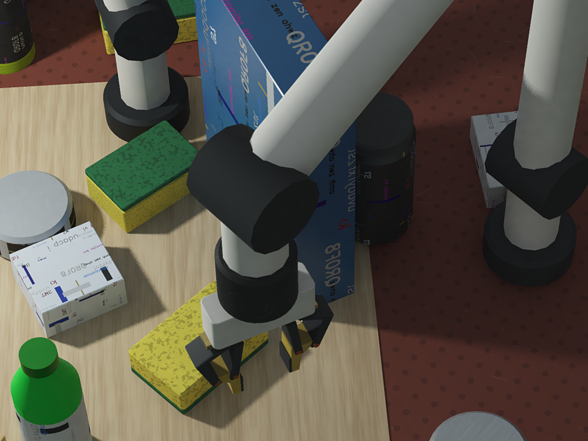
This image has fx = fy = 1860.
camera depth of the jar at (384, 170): 1.6 metres
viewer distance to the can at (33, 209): 1.68 metres
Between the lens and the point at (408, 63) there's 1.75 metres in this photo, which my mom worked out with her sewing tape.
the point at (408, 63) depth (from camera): 1.75 metres
